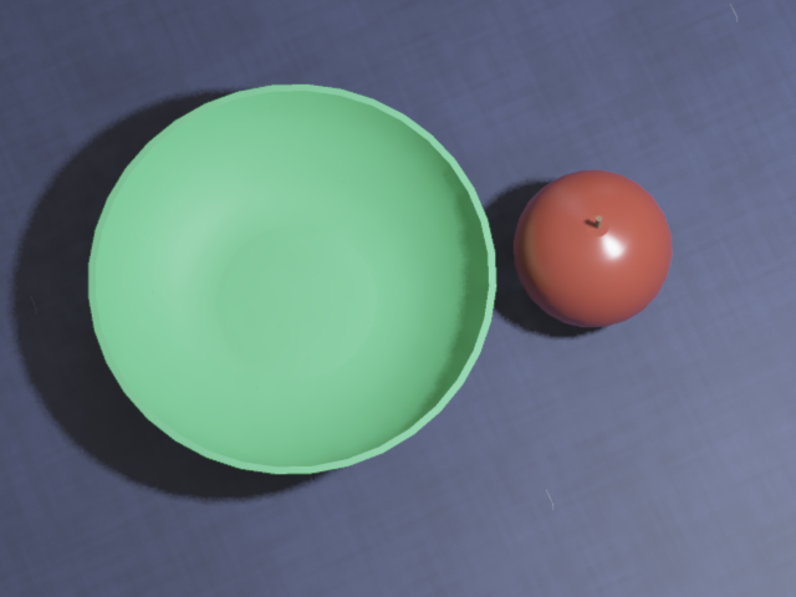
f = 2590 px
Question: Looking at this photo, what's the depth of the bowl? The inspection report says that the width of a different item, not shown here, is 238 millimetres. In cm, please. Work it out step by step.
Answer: Real span ~ 17.8 cm
Opposite edges: (90, 279), (495, 279)
Span in the image = 495 - 90 = 405 px
Distance from the camera = focal length * real span / span in the image = 2590 * 17.8 / 405 = 113.8 cm
